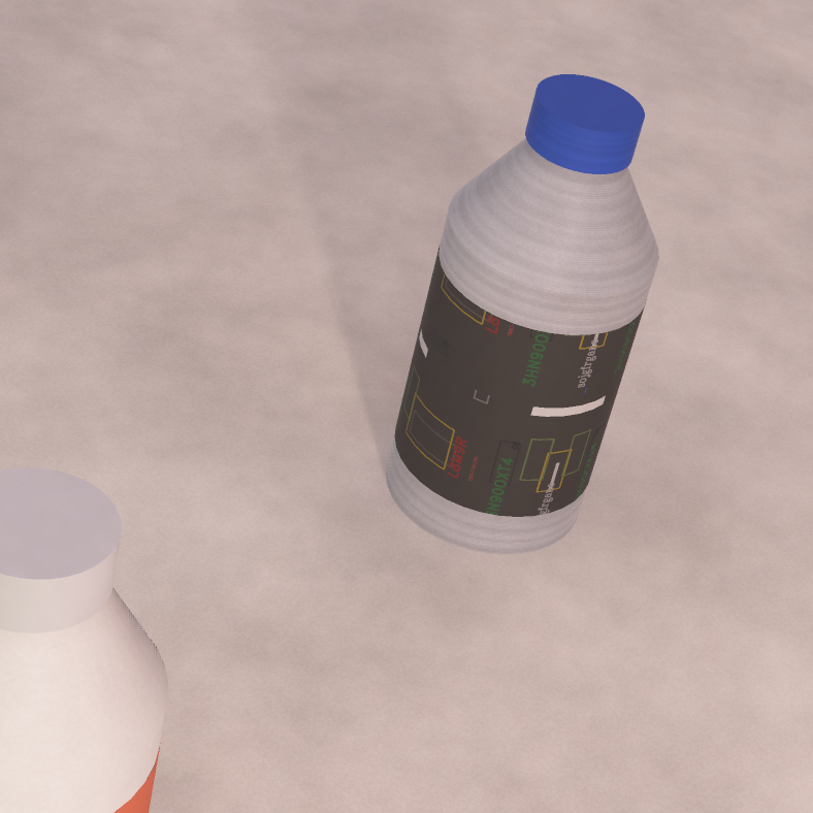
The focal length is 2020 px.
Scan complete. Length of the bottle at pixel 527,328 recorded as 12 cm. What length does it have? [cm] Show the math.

Physical size = 12.0 cm (from the question)
So the length is 12.0 cm.
